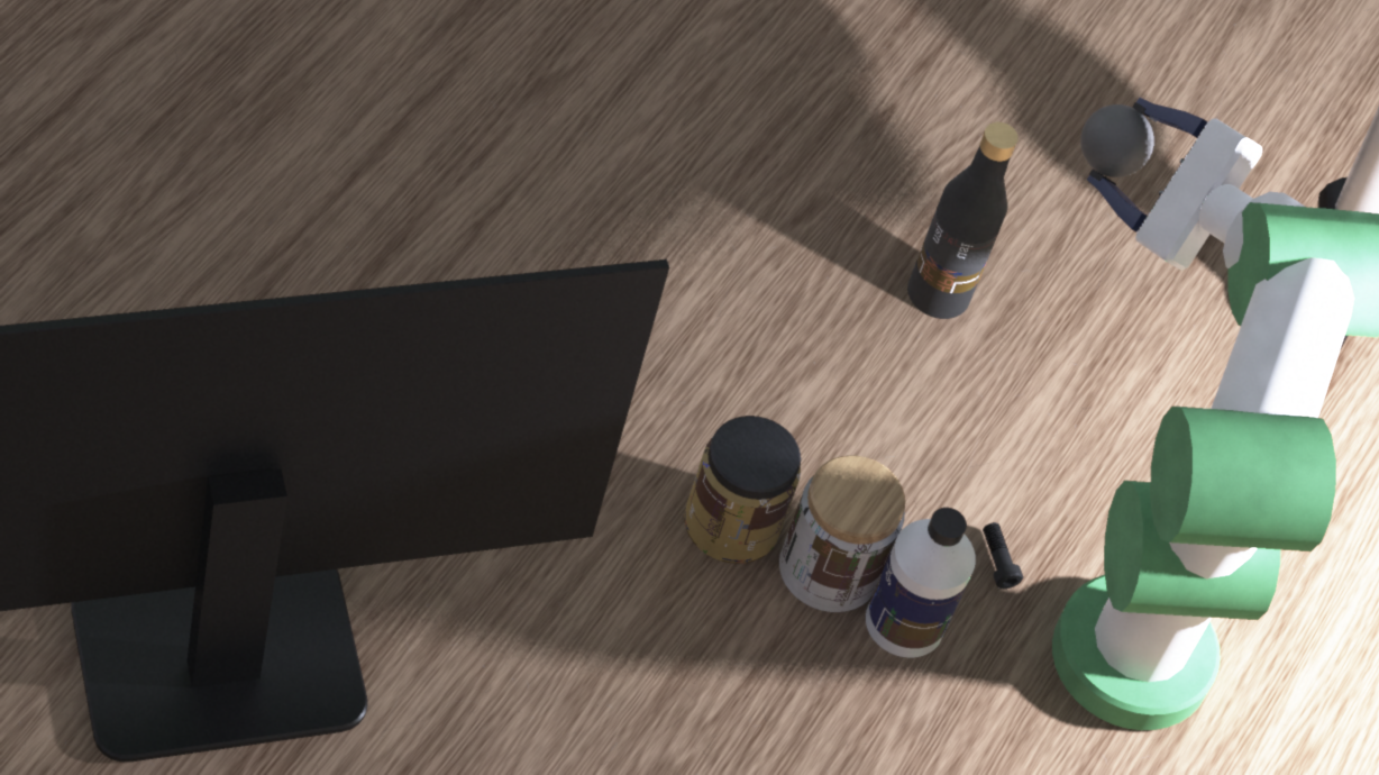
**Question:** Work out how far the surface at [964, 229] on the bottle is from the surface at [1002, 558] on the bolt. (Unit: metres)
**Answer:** 0.3 m

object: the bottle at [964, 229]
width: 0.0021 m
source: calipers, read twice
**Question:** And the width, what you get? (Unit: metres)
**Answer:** 0.0021 m can't be right. It looks like about 0.06 m.

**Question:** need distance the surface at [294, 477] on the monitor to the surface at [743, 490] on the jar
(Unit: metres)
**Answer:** 0.43 m

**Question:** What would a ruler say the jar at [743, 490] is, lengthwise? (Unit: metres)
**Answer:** 0.13 m

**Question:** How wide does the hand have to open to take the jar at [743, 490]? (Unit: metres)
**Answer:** 0.08 m

